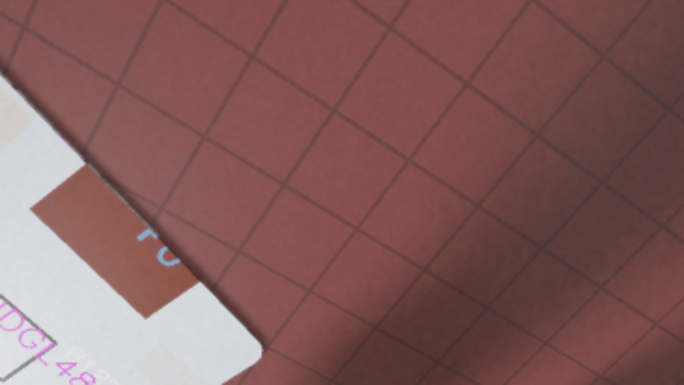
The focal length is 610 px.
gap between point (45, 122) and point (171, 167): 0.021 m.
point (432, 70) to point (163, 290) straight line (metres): 0.063
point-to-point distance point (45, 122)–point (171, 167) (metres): 0.021
